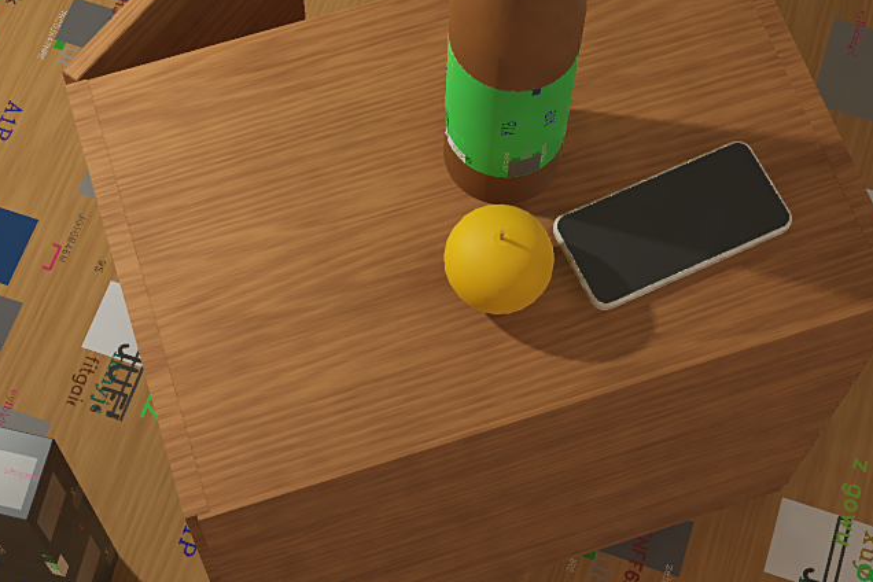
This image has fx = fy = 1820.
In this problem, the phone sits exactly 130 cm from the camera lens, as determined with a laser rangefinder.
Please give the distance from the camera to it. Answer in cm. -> 130
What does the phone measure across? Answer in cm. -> 7.7
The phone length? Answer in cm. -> 16
